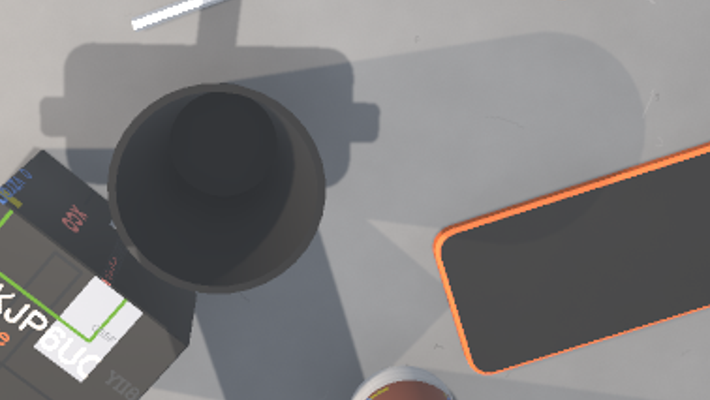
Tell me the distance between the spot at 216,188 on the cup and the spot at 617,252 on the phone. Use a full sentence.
The segment joining the spot at 216,188 on the cup and the spot at 617,252 on the phone has a length of 18.7 cm.

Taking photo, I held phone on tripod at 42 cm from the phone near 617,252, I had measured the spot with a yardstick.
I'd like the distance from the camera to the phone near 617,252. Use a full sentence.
In camera coordinates, the phone near 617,252 has a depth of 42 cm.

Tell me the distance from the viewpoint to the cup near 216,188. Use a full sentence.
The distance from the camera to the cup near 216,188 is 39.1 cm.

